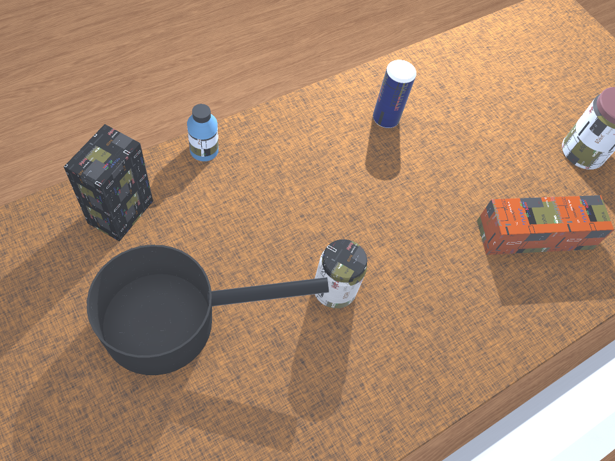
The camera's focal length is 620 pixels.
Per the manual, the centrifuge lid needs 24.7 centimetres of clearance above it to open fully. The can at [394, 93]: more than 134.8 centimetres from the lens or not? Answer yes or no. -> No
